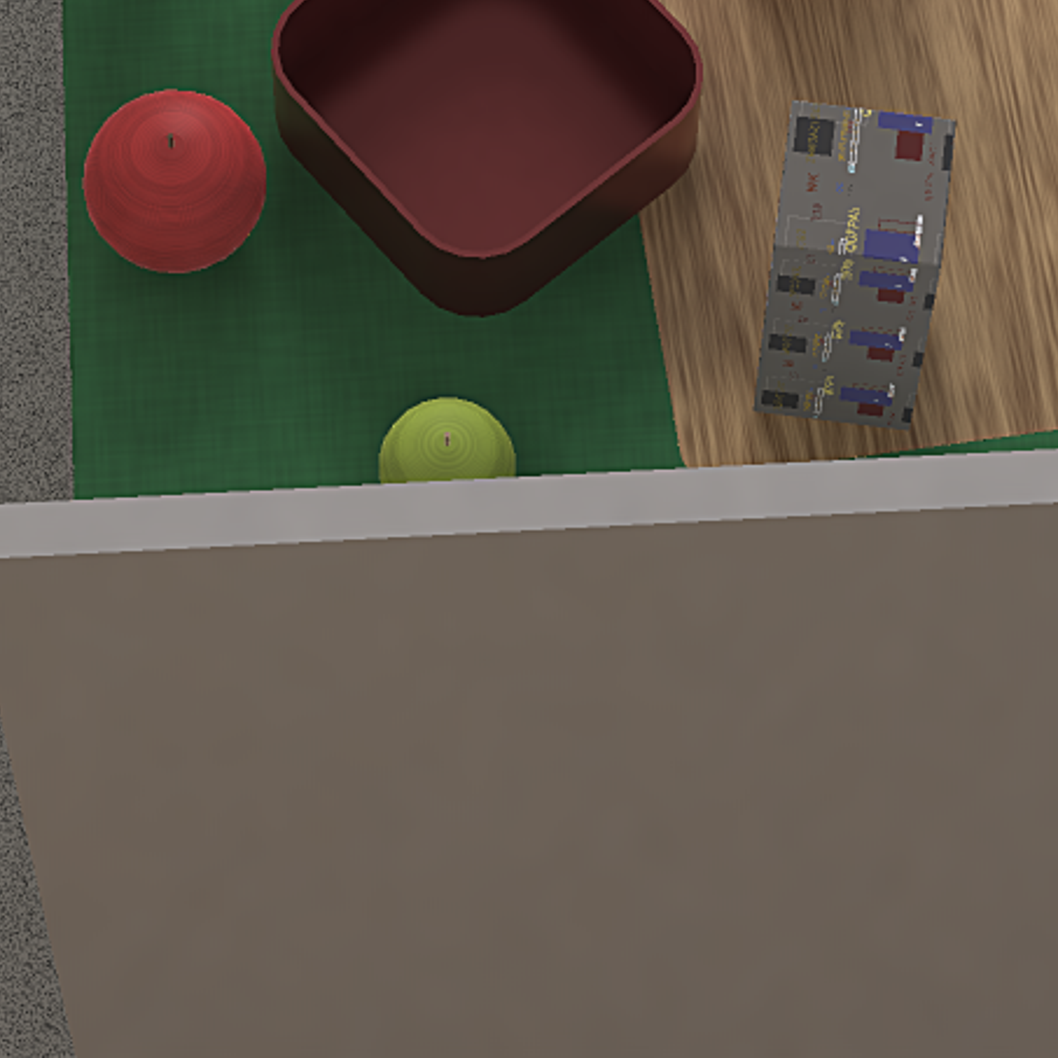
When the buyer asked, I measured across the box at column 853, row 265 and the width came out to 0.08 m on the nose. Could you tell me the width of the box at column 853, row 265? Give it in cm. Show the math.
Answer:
Real size = 8.0 cm (your figure)
So the width is 8.0 cm.
